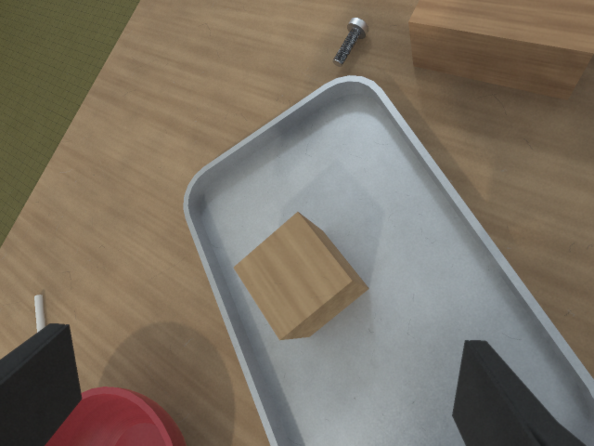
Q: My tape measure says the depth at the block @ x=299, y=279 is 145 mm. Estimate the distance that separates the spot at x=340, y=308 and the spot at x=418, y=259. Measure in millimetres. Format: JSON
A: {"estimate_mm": 40}
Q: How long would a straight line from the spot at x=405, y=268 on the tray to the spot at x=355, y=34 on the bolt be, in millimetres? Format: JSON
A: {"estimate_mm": 124}
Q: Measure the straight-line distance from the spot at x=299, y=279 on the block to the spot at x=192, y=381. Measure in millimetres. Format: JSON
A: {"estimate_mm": 93}
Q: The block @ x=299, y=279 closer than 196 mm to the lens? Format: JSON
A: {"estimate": true}
